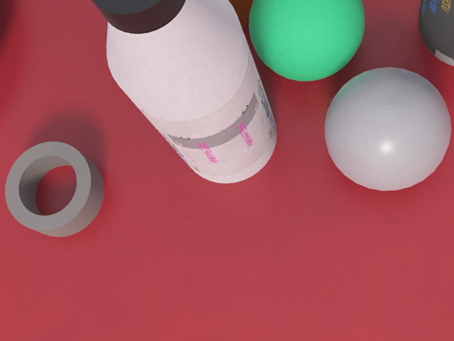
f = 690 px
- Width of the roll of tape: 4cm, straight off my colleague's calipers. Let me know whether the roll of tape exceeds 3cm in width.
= Yes
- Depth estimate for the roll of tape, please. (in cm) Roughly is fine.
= 29
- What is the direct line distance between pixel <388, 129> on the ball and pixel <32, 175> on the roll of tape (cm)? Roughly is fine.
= 15
